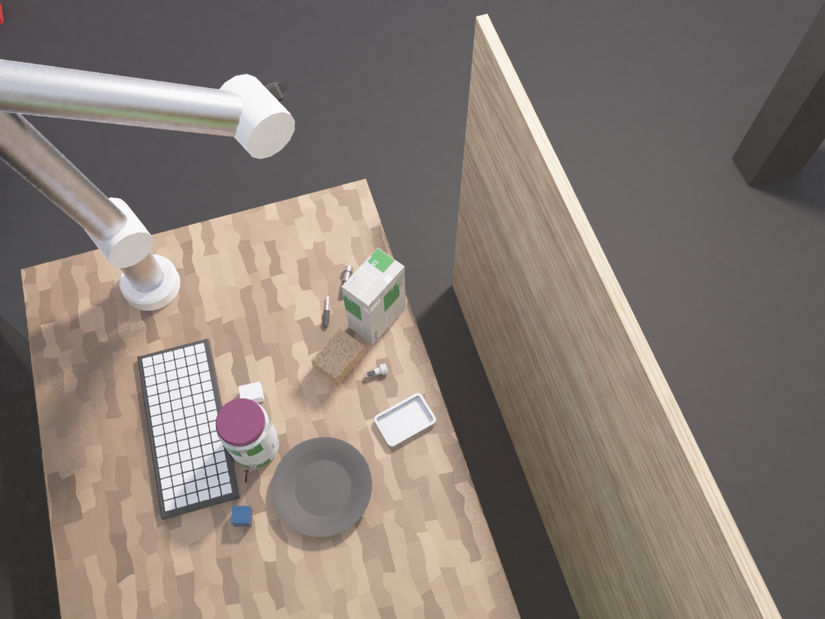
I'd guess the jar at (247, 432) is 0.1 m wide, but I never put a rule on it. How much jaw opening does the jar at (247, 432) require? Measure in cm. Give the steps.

Distance ≈ 124.9 cm
Edges: (226, 448), (268, 417)
Span in pixels = √((268 - 226)² + (448 - 417)²) = 52 px
Focal length ≈ 790 px
True span = distance × span in pixels / focal length = 124.9 × 52 / 790 = 8.2 cm
